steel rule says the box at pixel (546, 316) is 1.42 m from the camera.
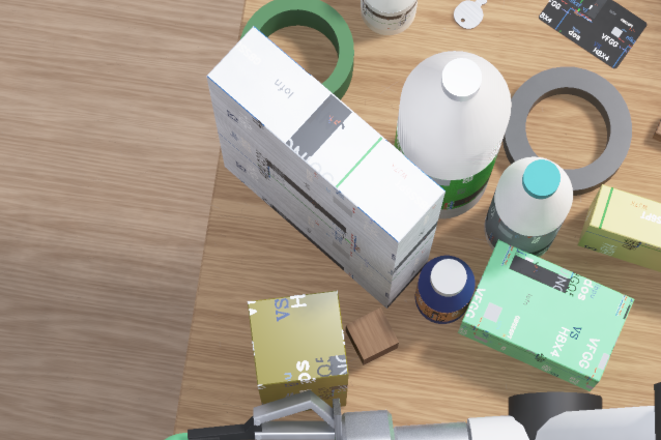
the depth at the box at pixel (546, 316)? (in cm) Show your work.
Depth = 142.0 cm (given)
No estimate is needed, so the answer is 142.0 cm.
